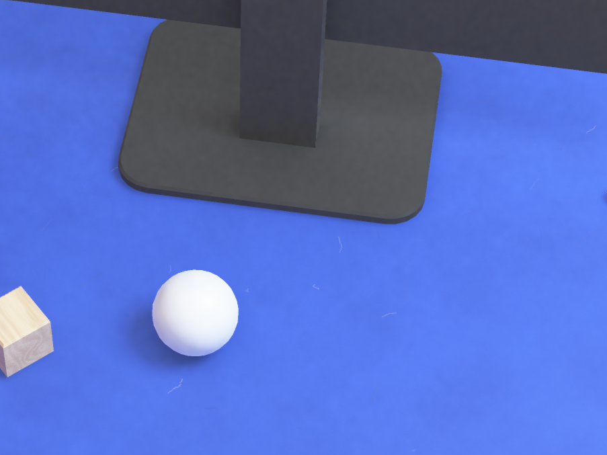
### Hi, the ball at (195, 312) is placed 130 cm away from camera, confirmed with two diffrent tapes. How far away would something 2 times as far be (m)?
It works out to 2.6 m.

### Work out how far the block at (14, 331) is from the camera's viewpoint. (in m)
The camera is 1.31 m from the block at (14, 331).

